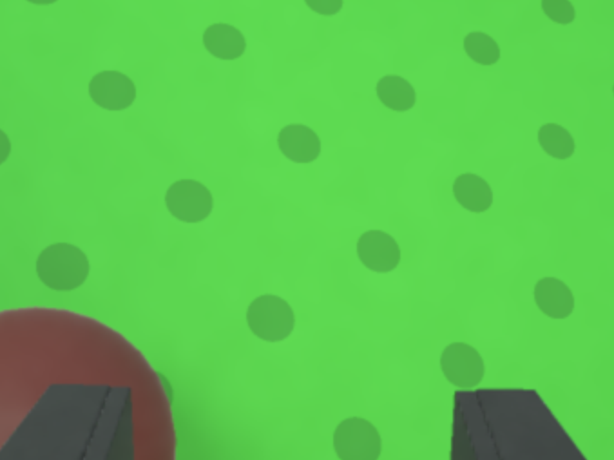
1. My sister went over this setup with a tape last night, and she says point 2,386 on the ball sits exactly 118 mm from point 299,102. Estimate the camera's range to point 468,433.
~114 mm.
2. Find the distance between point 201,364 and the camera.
~207 mm.
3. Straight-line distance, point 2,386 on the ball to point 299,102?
118 mm.
